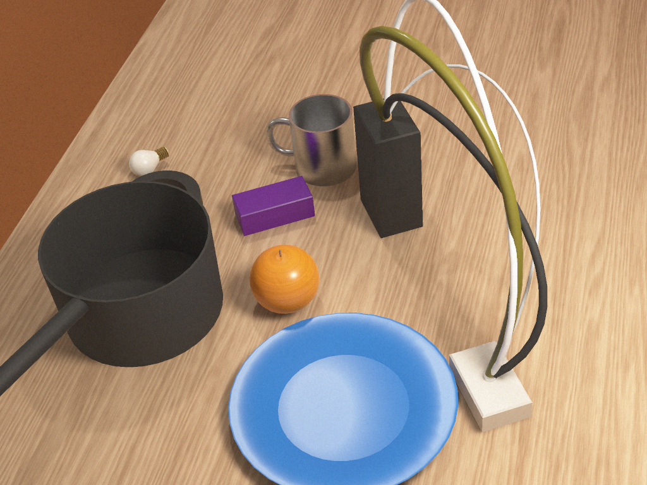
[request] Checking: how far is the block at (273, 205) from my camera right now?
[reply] 135.5cm.
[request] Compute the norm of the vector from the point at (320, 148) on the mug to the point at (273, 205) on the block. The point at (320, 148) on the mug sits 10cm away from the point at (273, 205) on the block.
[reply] 10cm.
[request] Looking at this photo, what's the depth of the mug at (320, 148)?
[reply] 137.9cm.
